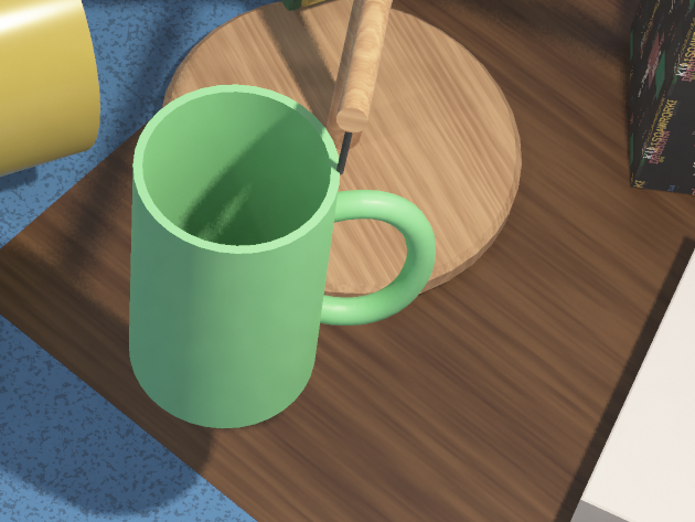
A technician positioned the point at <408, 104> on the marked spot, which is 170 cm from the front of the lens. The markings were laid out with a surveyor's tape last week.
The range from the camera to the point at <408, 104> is 170 cm.
